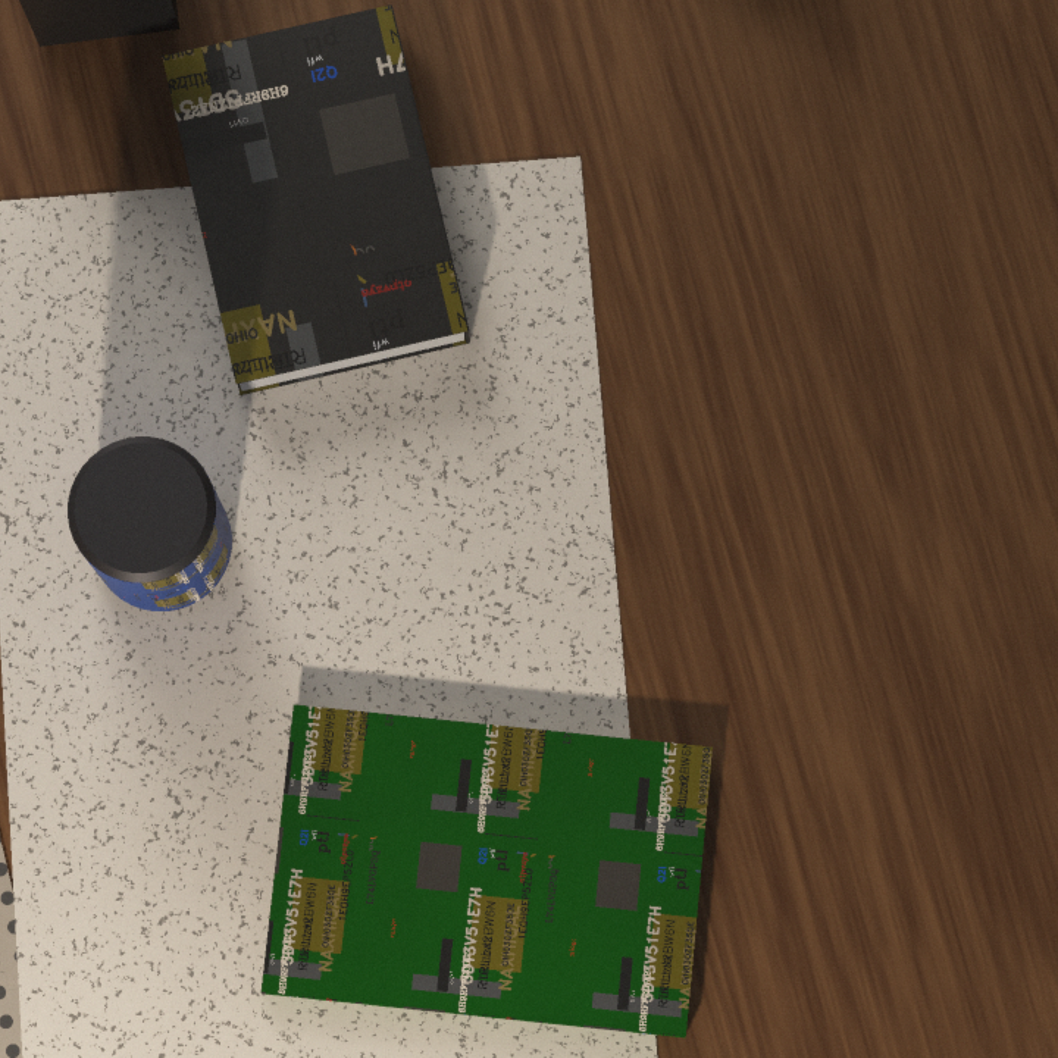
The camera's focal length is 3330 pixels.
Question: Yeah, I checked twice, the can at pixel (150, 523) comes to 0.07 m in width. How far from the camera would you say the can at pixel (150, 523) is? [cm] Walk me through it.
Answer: Physical size = 7.0 cm (as stated)
Edges: (85, 556), (214, 492)
Size in the image = sqrt((214 - 85)^2 + (556 - 492)^2) = 144 px
Depth = focal length * physical size / size in the image = 3330 * 7.0 / 144 = 161.9 cm
